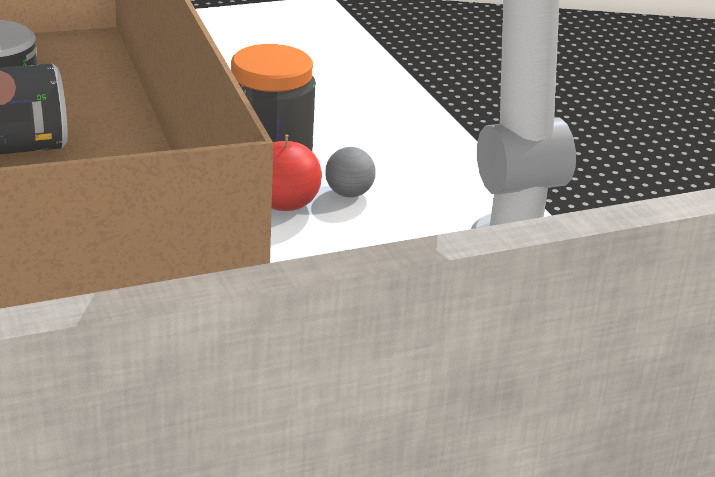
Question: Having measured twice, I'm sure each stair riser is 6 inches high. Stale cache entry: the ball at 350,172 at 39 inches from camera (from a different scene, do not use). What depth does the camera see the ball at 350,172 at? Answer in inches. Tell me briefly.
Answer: Roughly 43 inches from the viewpoint.

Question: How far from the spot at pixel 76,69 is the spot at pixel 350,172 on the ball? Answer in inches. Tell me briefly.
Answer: About 14 inches apart.

